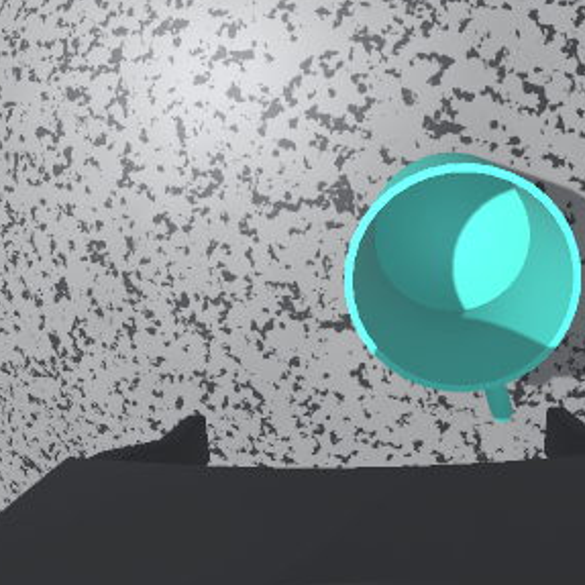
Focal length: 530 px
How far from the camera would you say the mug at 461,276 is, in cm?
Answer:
27.3
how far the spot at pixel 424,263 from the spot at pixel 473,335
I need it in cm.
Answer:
5.2
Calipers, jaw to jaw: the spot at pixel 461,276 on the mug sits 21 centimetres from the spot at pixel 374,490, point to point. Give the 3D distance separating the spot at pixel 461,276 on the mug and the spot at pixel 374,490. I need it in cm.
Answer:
21
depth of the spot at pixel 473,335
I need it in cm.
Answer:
24.4
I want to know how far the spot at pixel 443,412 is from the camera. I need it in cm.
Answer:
30.7
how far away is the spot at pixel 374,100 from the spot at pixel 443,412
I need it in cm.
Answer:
18.5
